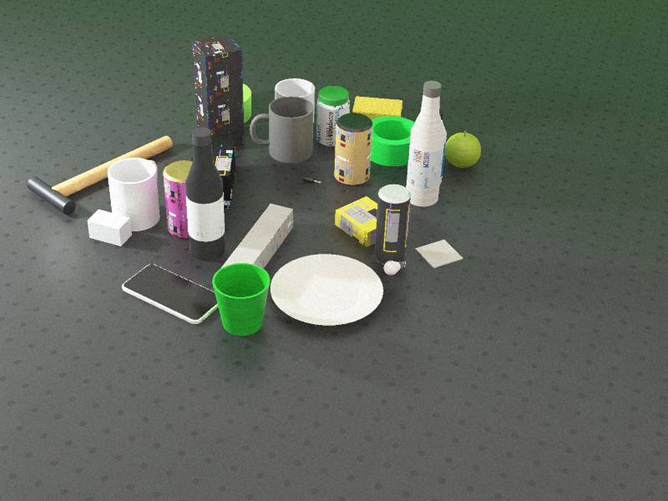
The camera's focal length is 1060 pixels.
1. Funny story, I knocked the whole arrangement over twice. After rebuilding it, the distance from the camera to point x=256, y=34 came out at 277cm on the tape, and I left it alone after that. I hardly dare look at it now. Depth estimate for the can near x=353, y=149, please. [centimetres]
215cm.
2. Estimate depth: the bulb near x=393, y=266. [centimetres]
195cm.
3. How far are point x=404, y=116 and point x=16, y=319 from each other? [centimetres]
103cm.
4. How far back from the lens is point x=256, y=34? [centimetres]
277cm.
